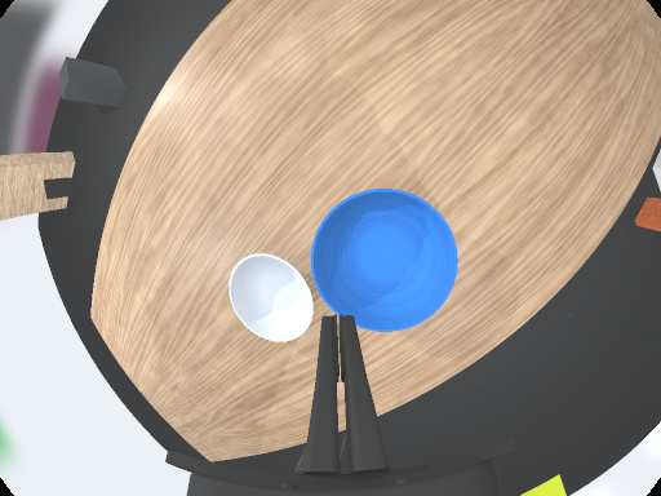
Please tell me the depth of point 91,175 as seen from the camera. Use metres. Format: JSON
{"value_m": 1.469}

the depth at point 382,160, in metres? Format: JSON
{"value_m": 0.257}

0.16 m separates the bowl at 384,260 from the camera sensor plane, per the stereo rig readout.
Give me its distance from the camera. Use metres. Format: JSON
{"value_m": 0.16}

